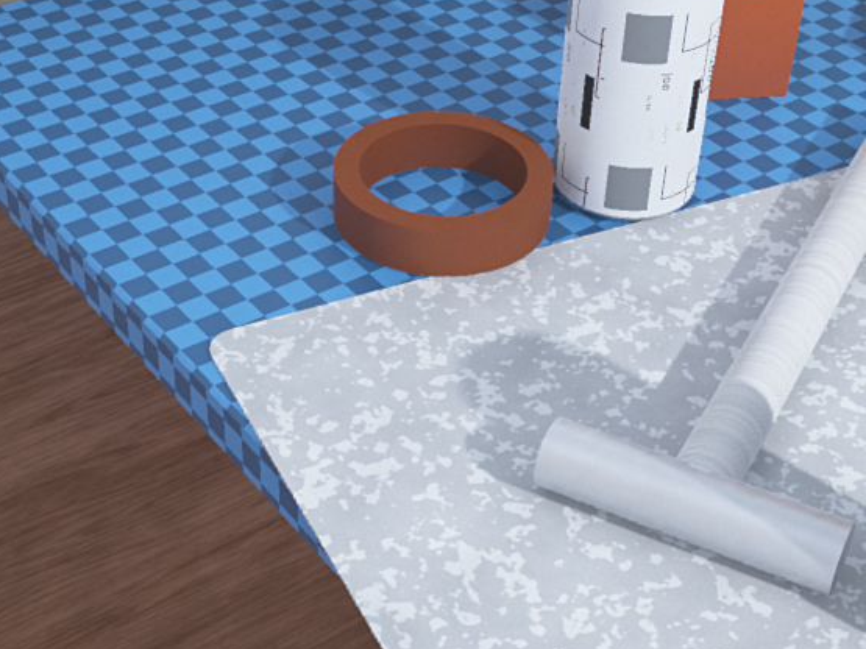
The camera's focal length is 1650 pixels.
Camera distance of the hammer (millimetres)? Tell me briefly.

Roughly 603 millimeters from the viewpoint.

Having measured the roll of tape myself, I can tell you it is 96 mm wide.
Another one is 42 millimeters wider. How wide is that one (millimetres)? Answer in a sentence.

That comes to 138 millimeters.

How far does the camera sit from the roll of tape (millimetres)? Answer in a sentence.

That's 702 millimeters.

